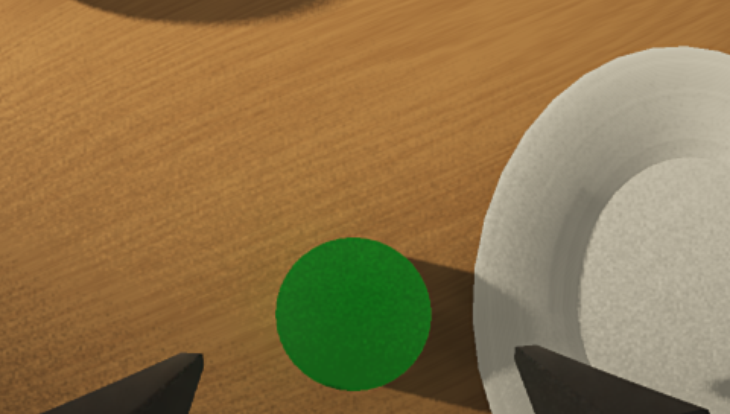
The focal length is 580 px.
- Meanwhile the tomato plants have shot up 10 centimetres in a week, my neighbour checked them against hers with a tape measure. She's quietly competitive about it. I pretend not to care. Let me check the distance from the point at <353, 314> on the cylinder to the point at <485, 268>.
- About 4.1 centimetres, straight-line.
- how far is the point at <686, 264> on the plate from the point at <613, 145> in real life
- Around 4.9 centimetres, point to point.
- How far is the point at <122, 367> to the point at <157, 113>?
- Around 8.6 centimetres.
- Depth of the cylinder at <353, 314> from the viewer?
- Somewhere near 15 centimetres.
